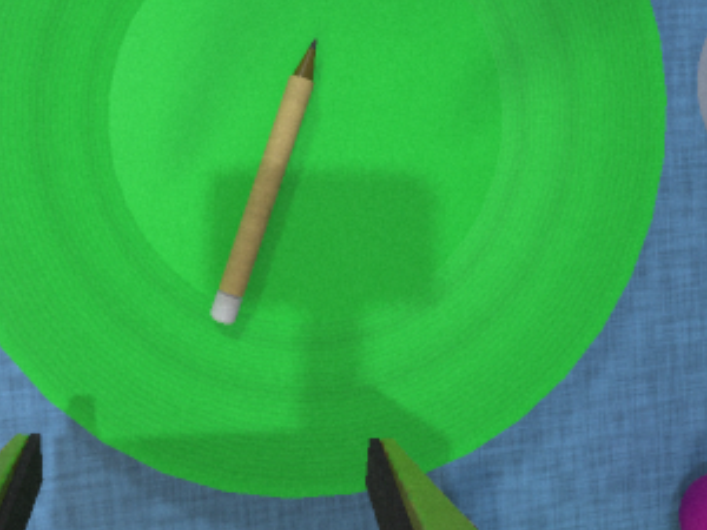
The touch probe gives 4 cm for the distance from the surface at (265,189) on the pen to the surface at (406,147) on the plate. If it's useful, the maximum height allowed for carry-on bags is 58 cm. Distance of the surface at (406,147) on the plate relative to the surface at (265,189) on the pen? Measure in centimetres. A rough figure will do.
4

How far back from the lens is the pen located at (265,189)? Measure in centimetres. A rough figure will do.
15

